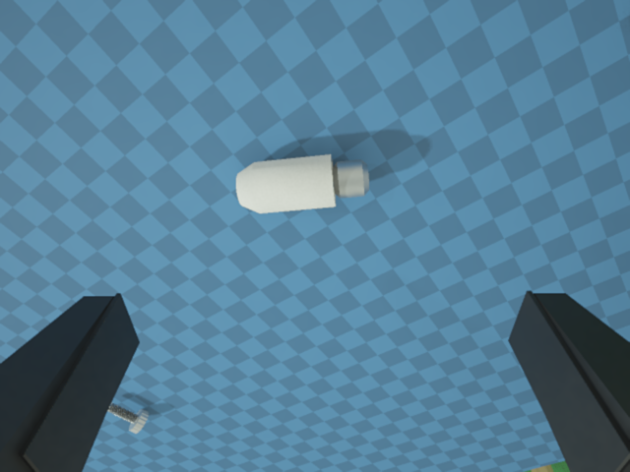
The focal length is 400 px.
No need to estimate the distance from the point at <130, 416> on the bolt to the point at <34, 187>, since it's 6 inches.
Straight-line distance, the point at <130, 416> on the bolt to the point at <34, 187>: 6 inches.
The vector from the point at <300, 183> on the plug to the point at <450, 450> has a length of 9 inches.
